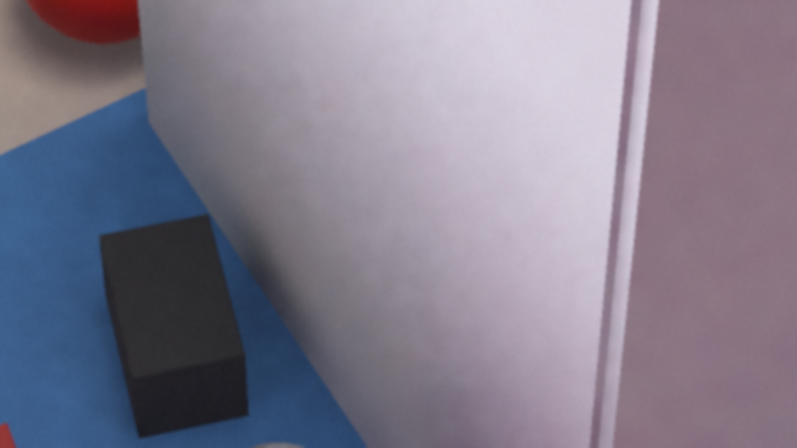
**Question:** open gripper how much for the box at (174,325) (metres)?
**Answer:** Looks like 0.05 m.

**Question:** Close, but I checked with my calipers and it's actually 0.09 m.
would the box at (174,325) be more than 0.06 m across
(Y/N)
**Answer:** Y

